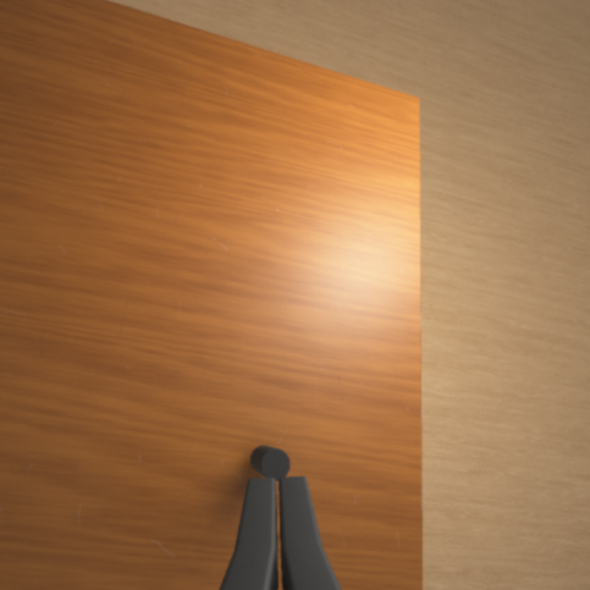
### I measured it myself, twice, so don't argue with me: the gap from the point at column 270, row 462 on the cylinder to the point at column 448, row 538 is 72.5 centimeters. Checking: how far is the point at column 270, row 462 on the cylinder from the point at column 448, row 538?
72.5 centimeters

